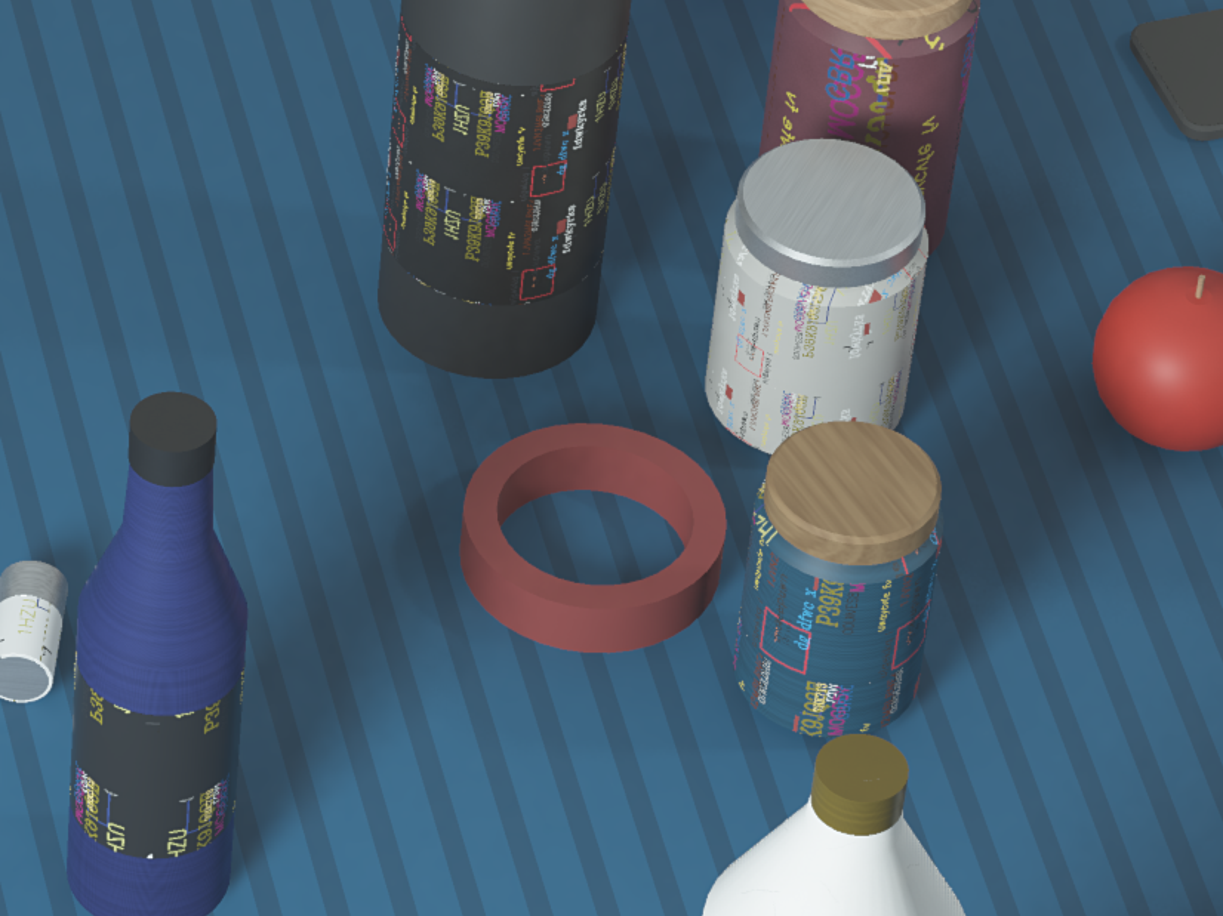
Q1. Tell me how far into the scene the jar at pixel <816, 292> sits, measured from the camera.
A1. 2.78 m

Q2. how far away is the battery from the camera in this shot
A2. 2.7 m

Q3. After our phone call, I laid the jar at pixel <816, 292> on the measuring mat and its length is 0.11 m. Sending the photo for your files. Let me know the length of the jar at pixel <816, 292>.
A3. 0.11 m

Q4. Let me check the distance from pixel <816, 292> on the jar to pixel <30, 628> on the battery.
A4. 0.32 m

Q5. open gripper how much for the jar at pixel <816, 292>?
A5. 0.08 m

